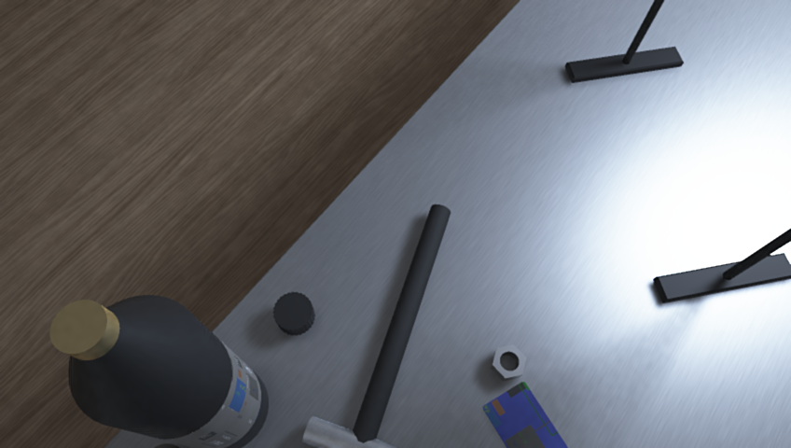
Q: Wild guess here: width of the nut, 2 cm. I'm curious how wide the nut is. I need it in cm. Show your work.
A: Distance ≈ 59.4 cm
Edge pixels: (495, 350), (521, 375)
Size in pixels = sqrt((521 - 495)^2 + (375 - 350)^2) = 36 px
Focal length ≈ 570 px
Physical size = distance * size in pixels / focal length = 59.4 * 36 / 570 = 3.8 cm
